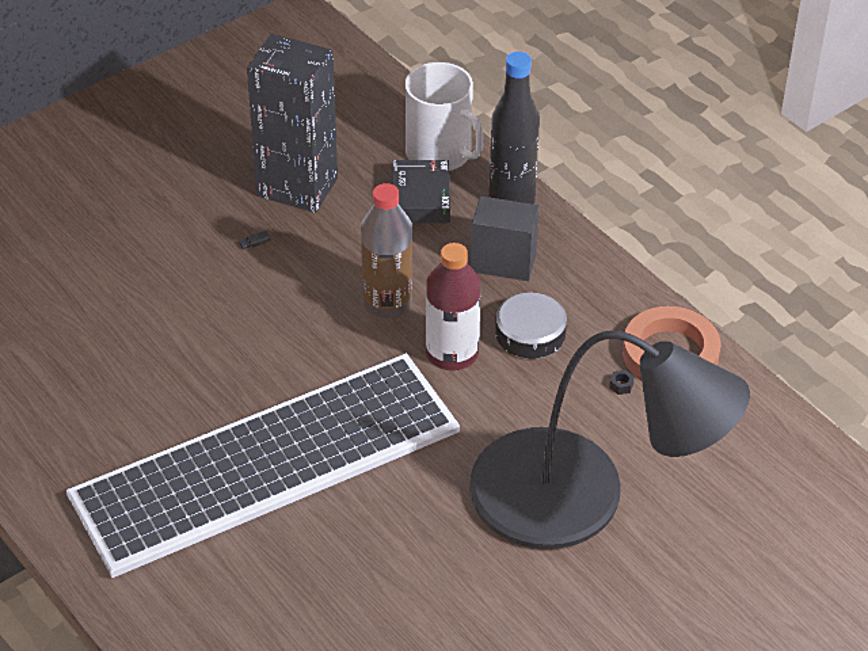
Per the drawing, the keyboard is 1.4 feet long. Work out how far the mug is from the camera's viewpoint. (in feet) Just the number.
8.4
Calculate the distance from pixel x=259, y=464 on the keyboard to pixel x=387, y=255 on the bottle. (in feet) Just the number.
1
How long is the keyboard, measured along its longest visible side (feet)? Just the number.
1.4
